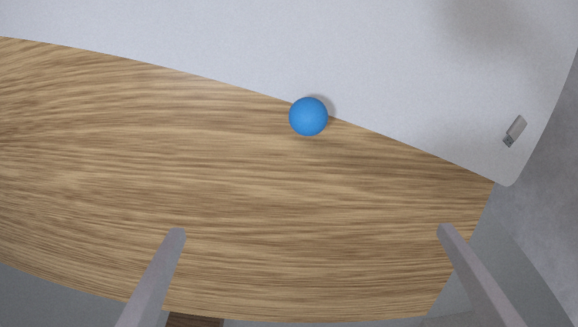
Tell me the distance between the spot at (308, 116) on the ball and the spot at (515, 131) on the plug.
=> ~222 mm
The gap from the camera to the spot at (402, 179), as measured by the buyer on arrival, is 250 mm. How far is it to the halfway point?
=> 125 mm
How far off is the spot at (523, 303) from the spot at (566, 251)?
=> ~1925 mm
